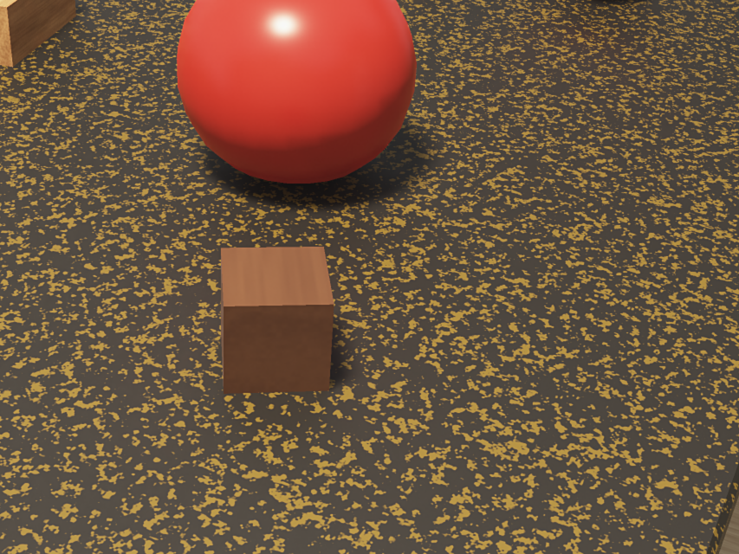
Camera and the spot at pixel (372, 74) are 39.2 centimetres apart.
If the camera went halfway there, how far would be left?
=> 19.6 centimetres
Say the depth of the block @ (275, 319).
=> 32.1 centimetres
